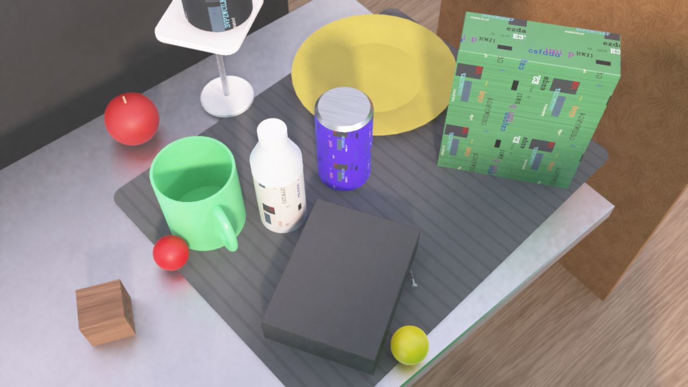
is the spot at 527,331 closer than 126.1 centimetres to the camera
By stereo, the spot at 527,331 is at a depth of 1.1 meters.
Yes.

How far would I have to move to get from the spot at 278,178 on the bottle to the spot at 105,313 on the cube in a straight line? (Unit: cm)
I get 17.9 centimetres.

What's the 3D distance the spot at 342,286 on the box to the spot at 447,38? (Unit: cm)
Straight line: 61.8 centimetres.

